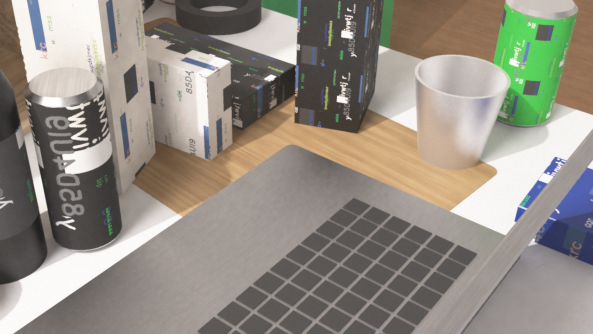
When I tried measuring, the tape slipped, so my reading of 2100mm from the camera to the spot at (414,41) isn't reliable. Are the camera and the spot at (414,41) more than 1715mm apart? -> Yes.
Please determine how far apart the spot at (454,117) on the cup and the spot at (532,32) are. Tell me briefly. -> Just about 125mm.
